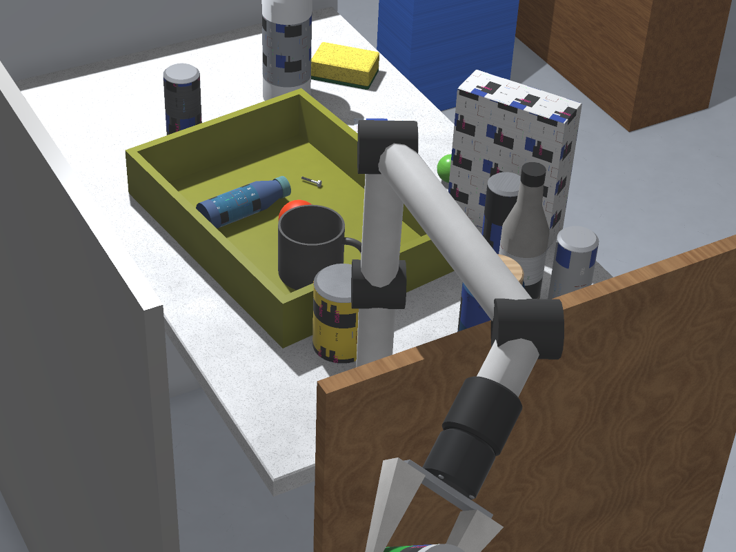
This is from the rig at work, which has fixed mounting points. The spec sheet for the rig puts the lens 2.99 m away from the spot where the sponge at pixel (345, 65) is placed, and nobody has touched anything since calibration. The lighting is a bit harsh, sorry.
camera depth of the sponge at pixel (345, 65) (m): 2.99
